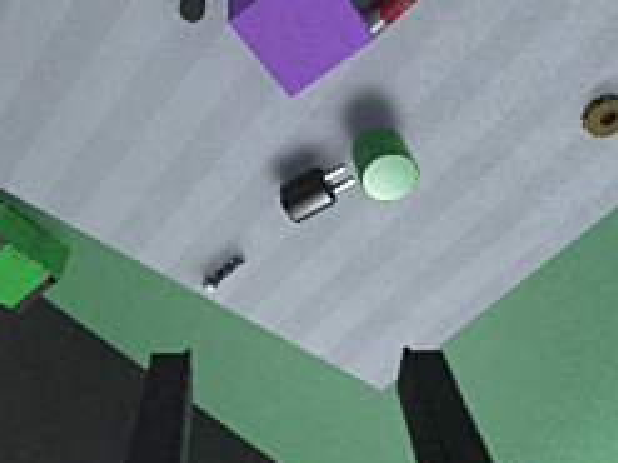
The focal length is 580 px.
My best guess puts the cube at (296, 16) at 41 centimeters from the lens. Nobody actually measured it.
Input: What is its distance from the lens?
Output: The scene depth at the cube at (296, 16) is 29.4 centimeters.
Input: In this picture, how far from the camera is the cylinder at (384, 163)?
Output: Measured from the camera, the cylinder at (384, 163) is 38.4 centimeters away.
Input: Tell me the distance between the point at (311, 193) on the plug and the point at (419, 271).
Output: The vector from the point at (311, 193) on the plug to the point at (419, 271) has a length of 13.9 centimeters.
